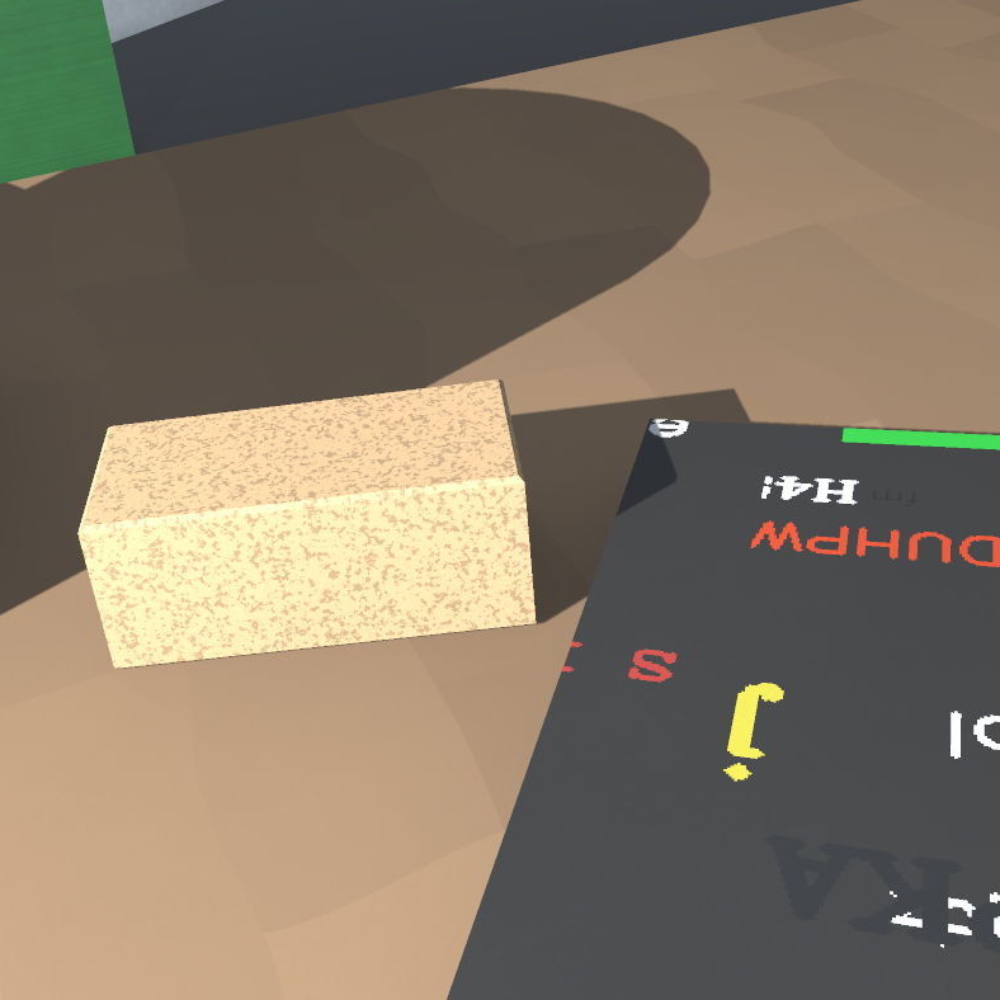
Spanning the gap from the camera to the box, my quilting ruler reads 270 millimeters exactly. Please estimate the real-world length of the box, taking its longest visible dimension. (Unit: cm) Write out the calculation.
Distance from the camera ~ 27.0 cm (your figure)
Endpoints: (83, 550), (526, 500)
Size in pixels = sqrt((526 - 83)**2 + (550 - 500)**2) = 446 px
Focal length ~ 1460 px
Real size = distance from the camera * size in pixels / focal length = 27.0 * 446 / 1460 = 8.2 cm
